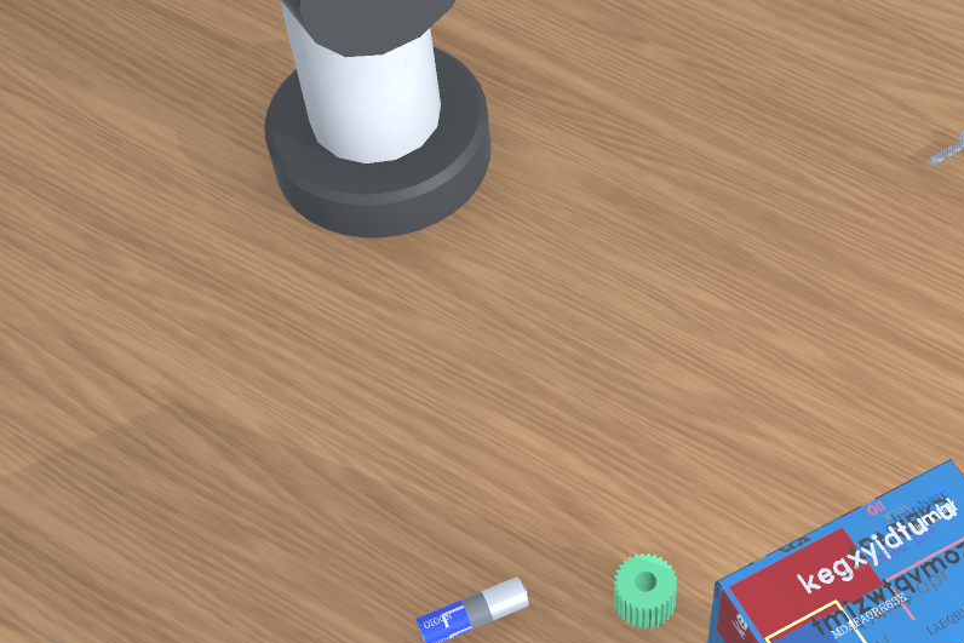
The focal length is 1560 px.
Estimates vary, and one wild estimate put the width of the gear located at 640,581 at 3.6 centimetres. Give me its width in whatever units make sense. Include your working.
Depth ≈ 69.1 cm
Edge pixels: (614, 591), (676, 591)
Size in the image = 676 − 614 = 62 px
Real size = depth × size in the image / focal length = 69.1 × 62 / 1560 = 2.7 cm
